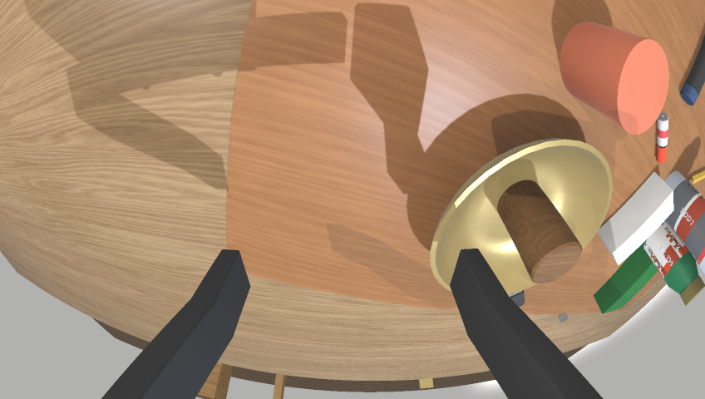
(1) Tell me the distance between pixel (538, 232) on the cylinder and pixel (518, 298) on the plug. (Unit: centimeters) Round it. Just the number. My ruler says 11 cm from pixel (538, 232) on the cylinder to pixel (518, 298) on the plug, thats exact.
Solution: 11
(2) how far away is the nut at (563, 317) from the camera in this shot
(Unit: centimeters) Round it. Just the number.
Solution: 20
